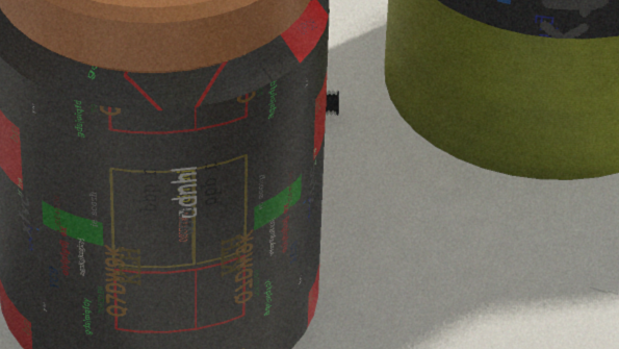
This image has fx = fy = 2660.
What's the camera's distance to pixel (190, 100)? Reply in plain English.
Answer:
Its depth is about 49.1cm.
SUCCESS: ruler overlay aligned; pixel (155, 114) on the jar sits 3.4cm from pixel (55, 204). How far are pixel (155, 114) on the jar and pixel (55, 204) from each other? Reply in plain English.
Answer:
Straight line: 3.4cm.
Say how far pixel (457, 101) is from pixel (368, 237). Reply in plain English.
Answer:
3.8cm
